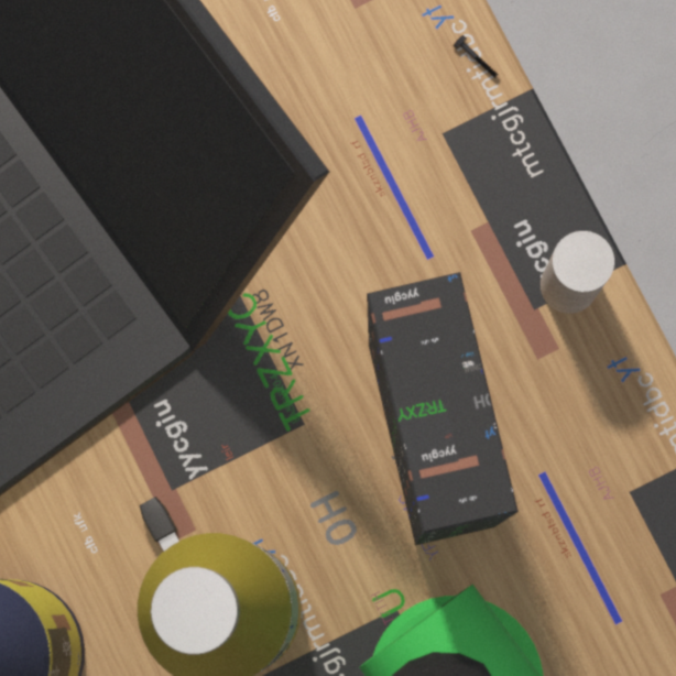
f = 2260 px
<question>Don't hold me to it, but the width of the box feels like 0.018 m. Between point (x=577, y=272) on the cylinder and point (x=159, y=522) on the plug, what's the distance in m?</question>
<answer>0.219</answer>
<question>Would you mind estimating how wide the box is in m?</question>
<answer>0.04</answer>
